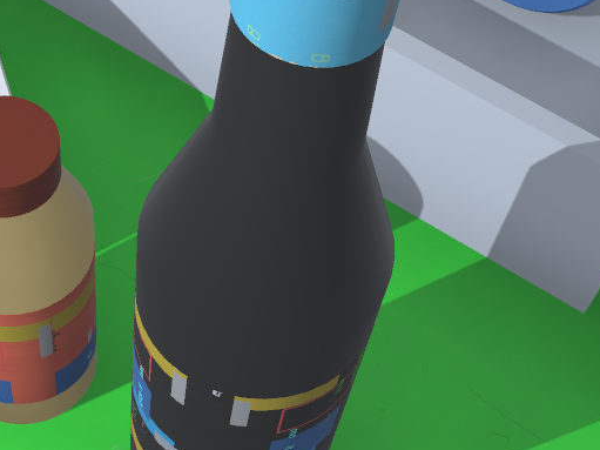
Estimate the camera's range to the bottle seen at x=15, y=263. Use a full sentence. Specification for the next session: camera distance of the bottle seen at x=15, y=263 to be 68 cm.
Measured from the camera, the bottle seen at x=15, y=263 is 32.2 cm away.
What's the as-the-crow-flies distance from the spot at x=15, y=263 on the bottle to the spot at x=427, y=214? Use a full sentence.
The distance from the spot at x=15, y=263 on the bottle to the spot at x=427, y=214 is 18.3 cm.
